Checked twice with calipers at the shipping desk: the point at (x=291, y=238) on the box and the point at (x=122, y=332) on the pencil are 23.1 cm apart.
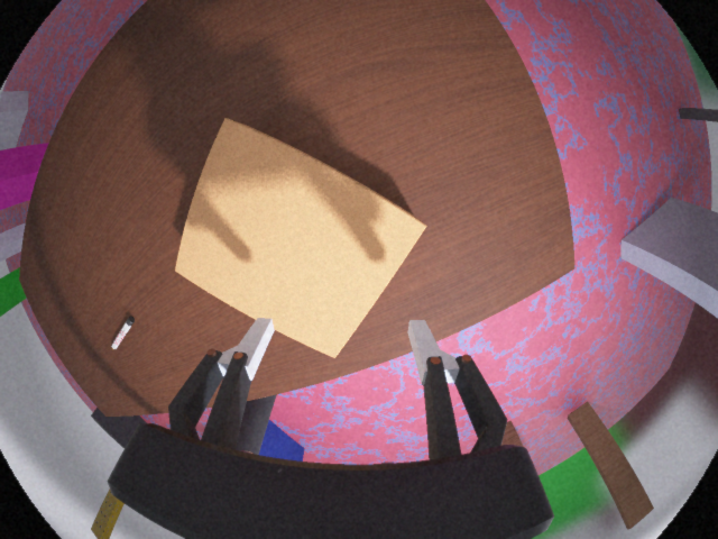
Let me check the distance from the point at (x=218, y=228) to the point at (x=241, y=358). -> 7.2 cm
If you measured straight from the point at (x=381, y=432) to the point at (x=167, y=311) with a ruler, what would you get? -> 107.9 cm
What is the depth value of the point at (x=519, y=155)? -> 12.2 cm
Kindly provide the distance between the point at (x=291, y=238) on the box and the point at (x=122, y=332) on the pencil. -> 23.1 cm
